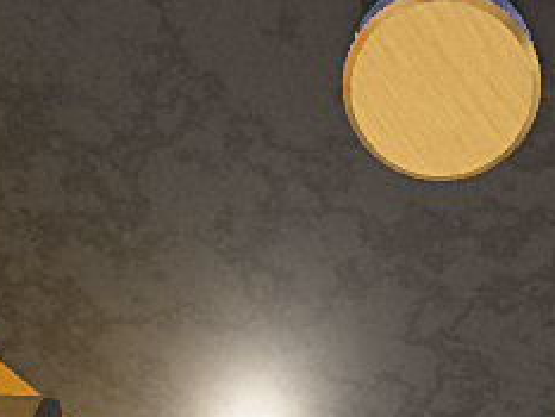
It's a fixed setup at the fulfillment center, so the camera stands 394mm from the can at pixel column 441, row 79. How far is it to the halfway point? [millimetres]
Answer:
197mm.
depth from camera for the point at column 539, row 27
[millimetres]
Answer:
413mm.
